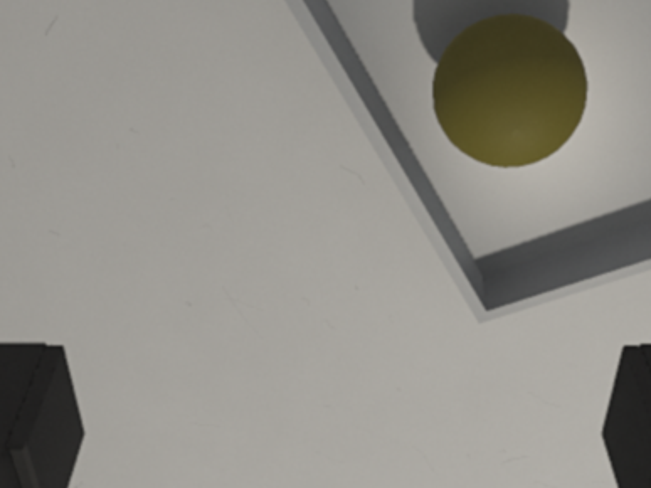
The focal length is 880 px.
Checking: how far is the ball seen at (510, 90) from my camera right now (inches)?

8.1 inches

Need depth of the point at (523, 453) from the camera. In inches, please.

14.2 inches

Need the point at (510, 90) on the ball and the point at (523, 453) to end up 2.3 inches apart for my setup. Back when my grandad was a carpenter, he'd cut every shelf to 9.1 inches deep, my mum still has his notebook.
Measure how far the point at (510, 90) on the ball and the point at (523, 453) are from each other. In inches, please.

7.8 inches

